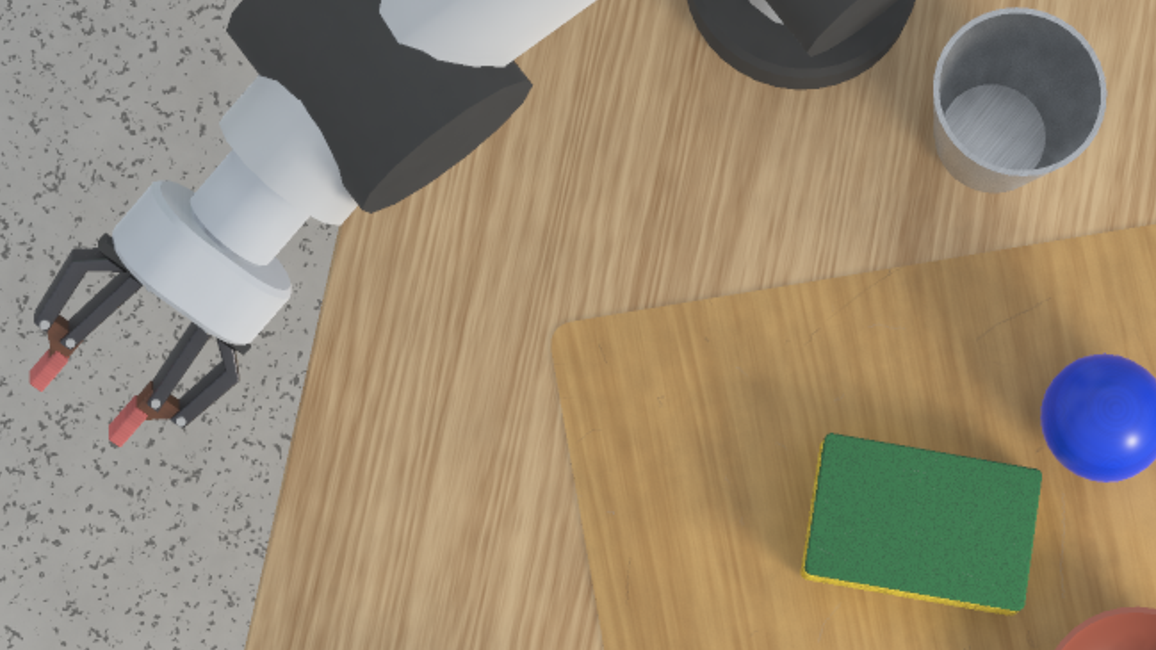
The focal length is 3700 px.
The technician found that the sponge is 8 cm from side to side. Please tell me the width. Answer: 8 cm
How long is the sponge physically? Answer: Approximately 12 cm
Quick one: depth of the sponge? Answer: Approximately 198 cm
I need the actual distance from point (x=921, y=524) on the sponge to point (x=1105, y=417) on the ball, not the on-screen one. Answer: Approximately 11 cm
